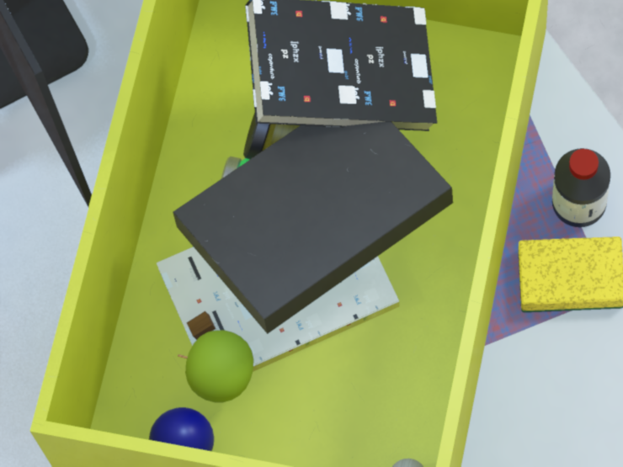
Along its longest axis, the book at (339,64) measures 0.2 m.
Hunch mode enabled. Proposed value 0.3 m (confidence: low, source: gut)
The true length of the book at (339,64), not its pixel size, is 0.2 m.
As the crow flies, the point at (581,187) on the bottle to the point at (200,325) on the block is 0.4 m.
